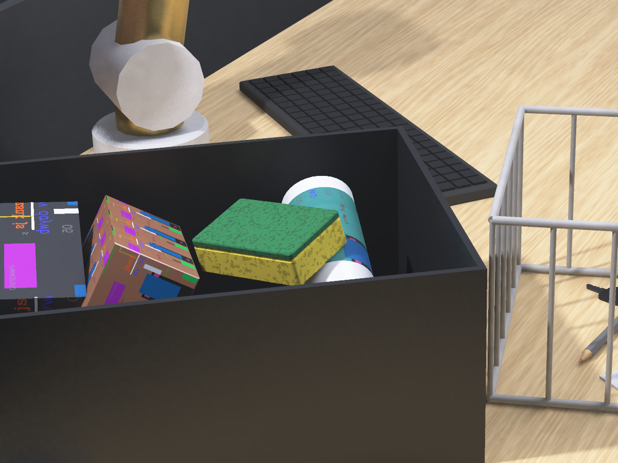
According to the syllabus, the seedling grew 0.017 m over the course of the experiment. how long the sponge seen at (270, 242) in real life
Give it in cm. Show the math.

Distance from the camera: about 138.8 cm
Edge pixels: (199, 233), (337, 251)
Size in the image = sqrt((337 - 199)^2 + (251 - 233)^2) = 139 px
Focal length: about 1690 px
Real size = distance from the camera * size in the image / focal length = 138.8 * 139 / 1690 = 11.4 cm
